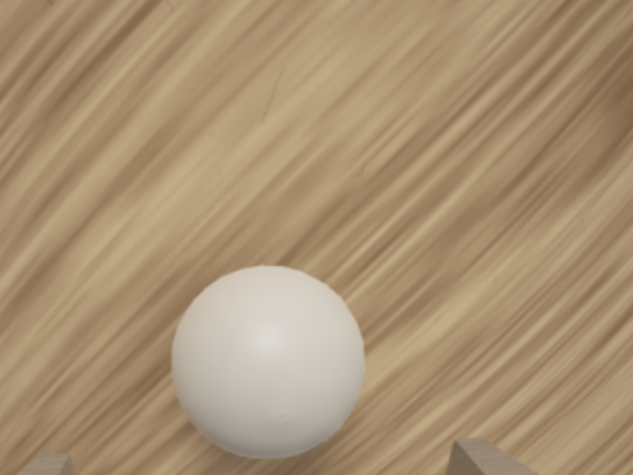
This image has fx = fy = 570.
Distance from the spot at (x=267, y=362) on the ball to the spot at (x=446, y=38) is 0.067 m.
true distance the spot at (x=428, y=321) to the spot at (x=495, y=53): 0.056 m
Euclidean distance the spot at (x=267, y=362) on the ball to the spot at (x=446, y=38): 0.067 m
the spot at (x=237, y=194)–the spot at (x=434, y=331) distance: 0.051 m
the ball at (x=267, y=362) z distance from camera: 0.079 m
